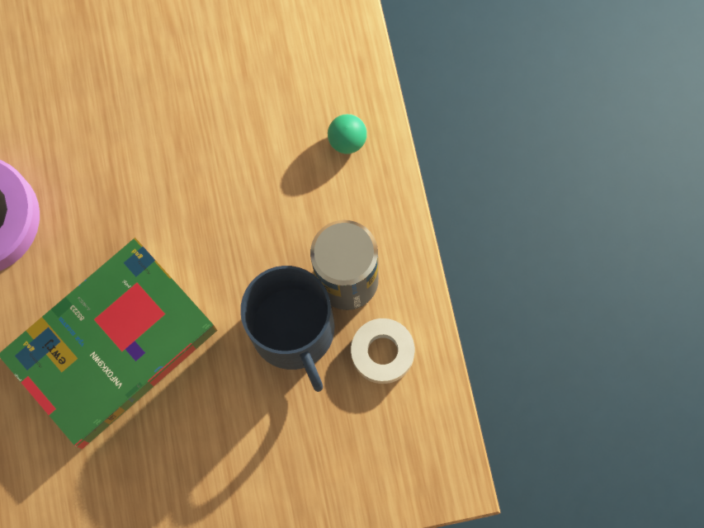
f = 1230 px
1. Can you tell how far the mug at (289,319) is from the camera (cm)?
About 130.1 centimetres.
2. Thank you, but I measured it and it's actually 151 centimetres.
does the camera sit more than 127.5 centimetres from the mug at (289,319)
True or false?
True.
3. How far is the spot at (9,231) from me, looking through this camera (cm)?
About 150.9 centimetres.
